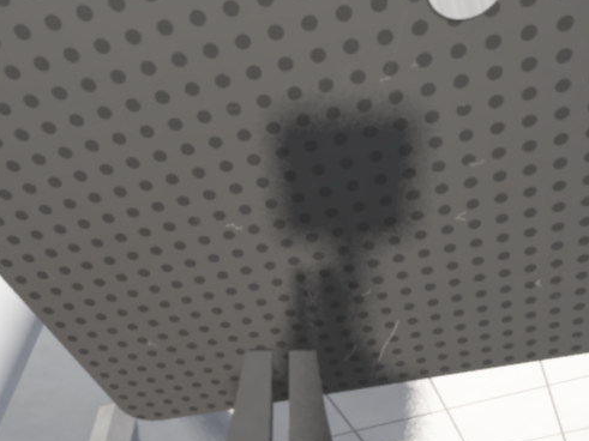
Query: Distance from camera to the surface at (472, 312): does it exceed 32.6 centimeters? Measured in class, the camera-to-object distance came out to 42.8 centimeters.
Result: Yes.
